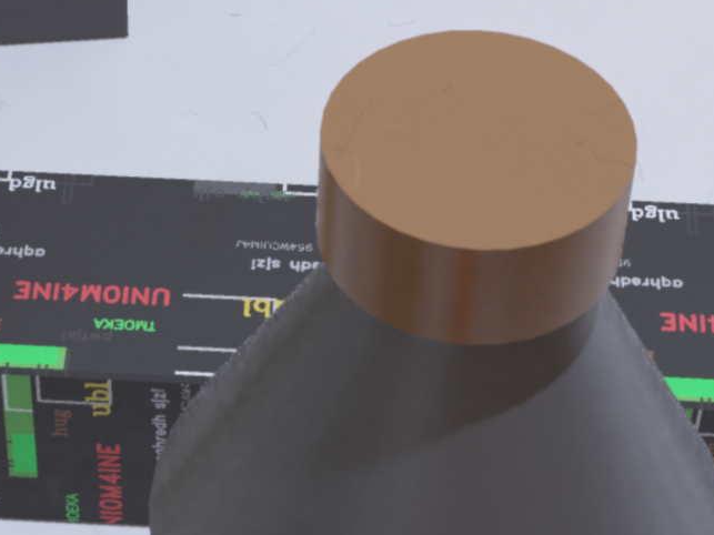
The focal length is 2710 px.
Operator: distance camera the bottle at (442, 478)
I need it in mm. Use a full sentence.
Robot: The camera sees the bottle at (442, 478) at a depth of 266 millimeters.
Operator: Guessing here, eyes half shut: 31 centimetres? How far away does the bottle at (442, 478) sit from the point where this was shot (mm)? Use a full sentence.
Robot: The bottle at (442, 478) is at a depth of 266 millimeters.
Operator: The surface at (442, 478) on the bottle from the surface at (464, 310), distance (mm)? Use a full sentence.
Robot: Taking depth into account, the surface at (442, 478) on the bottle and the surface at (464, 310) are 22 millimeters apart.
